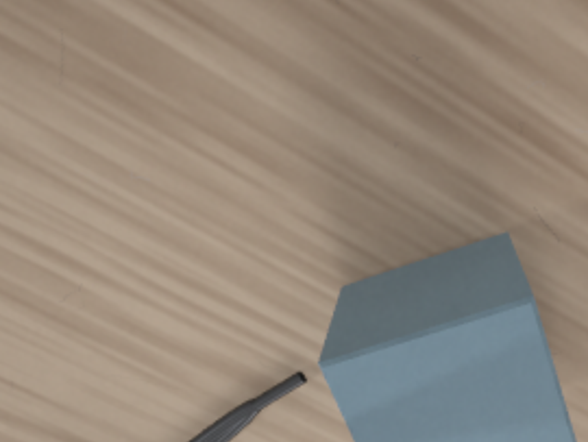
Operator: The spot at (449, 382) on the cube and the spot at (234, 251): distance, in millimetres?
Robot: 80 mm
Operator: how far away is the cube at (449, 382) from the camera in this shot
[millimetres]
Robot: 144 mm
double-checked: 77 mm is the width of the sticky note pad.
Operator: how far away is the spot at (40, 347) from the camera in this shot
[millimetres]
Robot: 219 mm
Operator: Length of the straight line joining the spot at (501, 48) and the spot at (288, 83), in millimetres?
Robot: 55 mm
